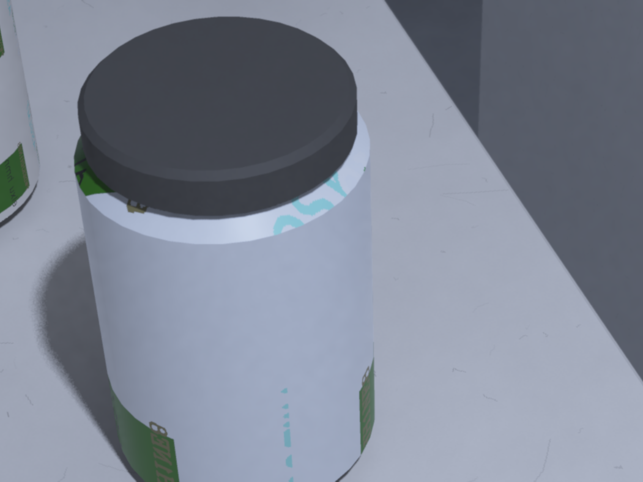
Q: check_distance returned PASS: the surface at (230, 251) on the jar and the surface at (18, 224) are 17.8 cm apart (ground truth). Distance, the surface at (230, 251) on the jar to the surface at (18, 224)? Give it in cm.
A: 17.8 cm.
